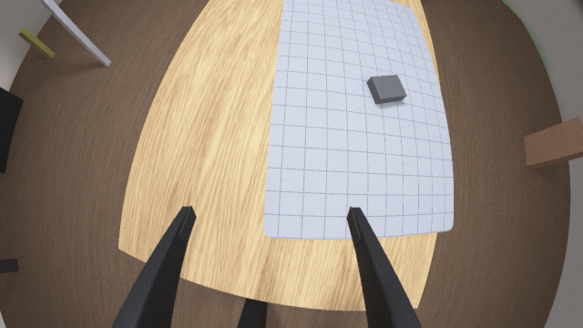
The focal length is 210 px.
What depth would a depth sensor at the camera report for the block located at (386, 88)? I'd estimate 32.4 cm.
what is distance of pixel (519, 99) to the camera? It's roughly 120.5 cm from the lens.
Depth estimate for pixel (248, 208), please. Depth: 30 cm.
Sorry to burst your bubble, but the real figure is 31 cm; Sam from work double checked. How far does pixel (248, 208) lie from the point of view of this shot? I'll go with the given 31 cm.
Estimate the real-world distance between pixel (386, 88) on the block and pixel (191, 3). I get 159.5 cm.
